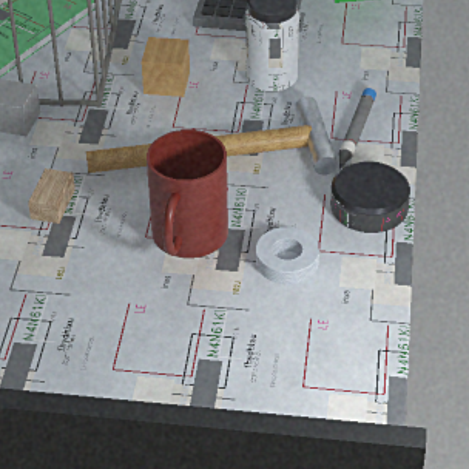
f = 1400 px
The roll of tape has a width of 6 cm.
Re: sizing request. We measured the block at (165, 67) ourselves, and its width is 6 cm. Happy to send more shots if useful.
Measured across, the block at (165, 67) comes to 6 cm.
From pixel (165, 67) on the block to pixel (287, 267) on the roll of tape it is 37 cm.
